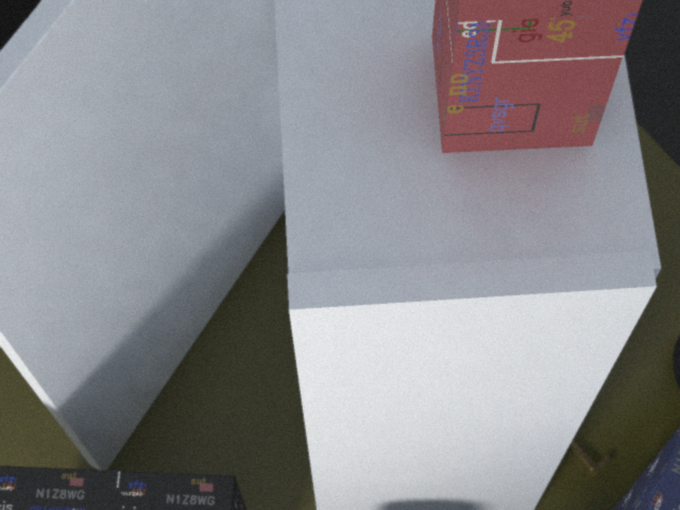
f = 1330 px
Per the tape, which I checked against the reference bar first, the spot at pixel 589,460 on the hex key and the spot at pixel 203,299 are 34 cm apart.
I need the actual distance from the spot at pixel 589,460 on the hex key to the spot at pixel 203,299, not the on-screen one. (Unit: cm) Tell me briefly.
Straight line: 34 cm.
